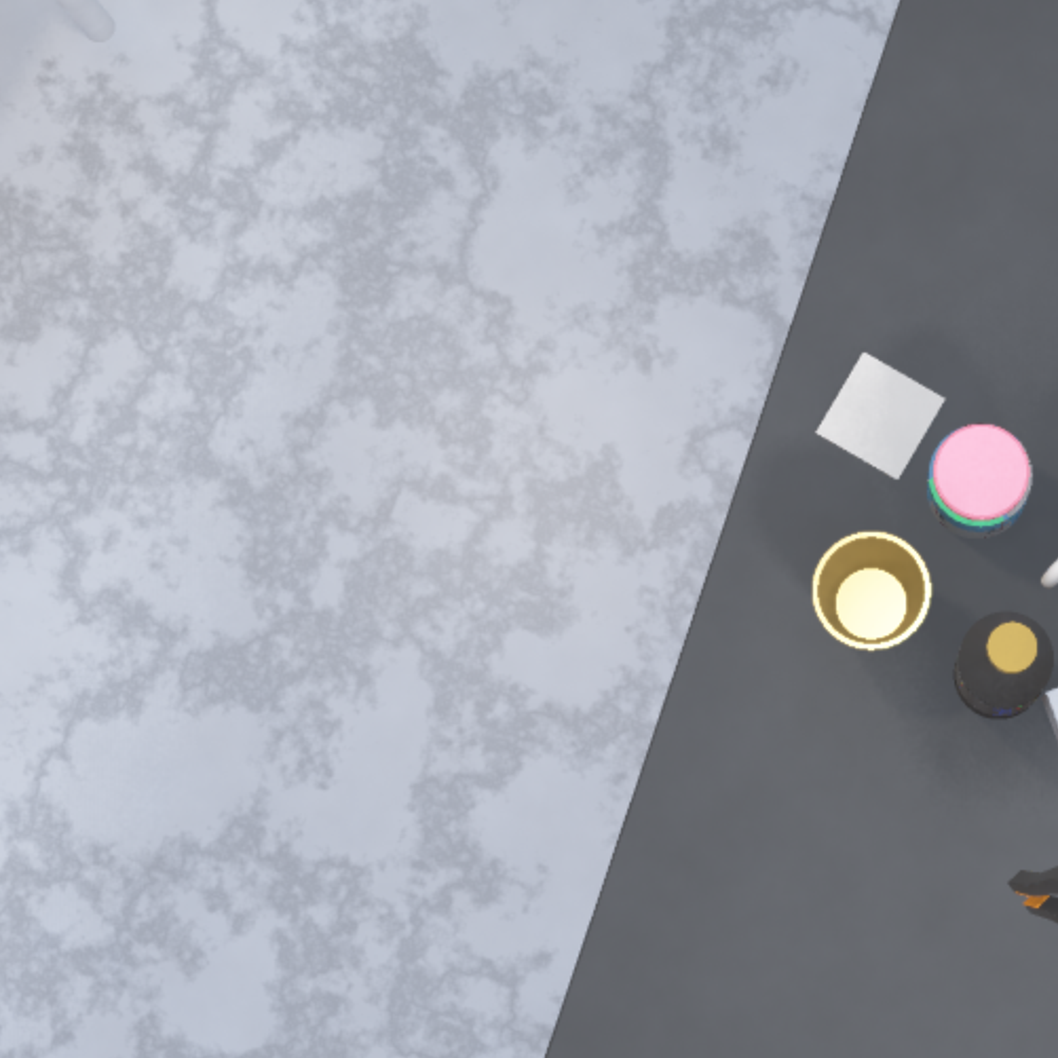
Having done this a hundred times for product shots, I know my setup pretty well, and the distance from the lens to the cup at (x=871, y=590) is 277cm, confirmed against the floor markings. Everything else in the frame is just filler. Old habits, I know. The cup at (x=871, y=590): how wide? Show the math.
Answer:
Distance from the camera = 277.0 cm (your figure)
Edges: (814, 590), (928, 590)
Span in the image = 928 − 814 = 114 px
Focal length ≈ 3680 px
True span = distance from the camera × span in the image ÷ focal length = 277.0 × 114 ÷ 3680 = 8.6 cm
